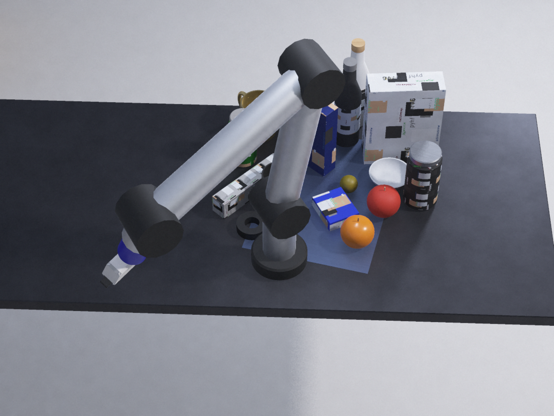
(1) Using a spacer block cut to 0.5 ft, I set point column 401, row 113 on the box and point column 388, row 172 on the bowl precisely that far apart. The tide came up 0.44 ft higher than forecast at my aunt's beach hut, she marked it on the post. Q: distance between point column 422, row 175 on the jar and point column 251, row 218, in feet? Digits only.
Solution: 1.2
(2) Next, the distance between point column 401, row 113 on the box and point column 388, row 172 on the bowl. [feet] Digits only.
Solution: 0.5
